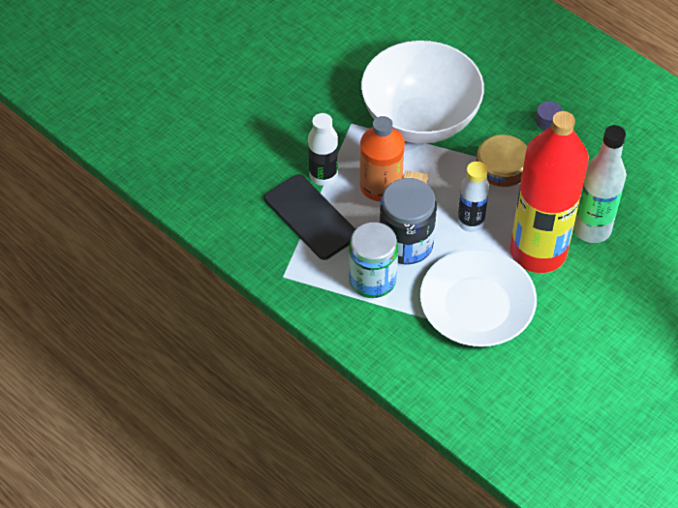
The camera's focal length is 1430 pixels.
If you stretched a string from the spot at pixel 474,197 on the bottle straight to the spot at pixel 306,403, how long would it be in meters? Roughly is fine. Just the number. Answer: 0.8
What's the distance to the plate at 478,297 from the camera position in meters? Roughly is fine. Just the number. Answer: 2.1
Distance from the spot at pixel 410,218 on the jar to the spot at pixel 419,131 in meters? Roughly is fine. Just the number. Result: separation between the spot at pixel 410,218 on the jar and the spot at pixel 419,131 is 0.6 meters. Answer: 0.6
